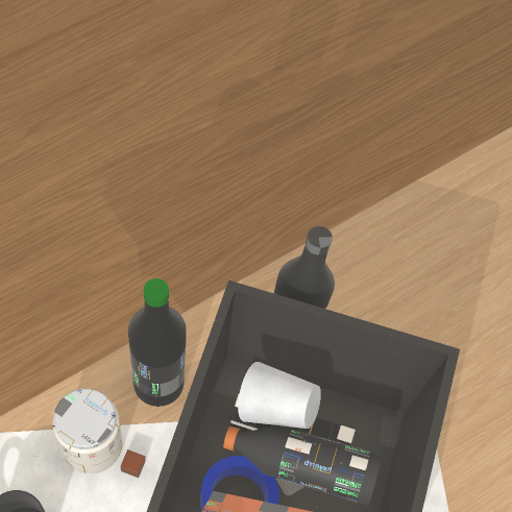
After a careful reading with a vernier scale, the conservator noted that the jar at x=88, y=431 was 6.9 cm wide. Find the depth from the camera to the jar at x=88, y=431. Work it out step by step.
Physical span ≈ 6.9 cm (as stated)
Edge pixels: (55, 436), (119, 425)
Span in the image = sqrt((119 - 55)^2 + (436 - 425)^2) = 65 px
Focal length ≈ 870 px
Distance from the camera = focal length * physical span / span in the image = 870 * 6.9 / 65 = 92.4 cm
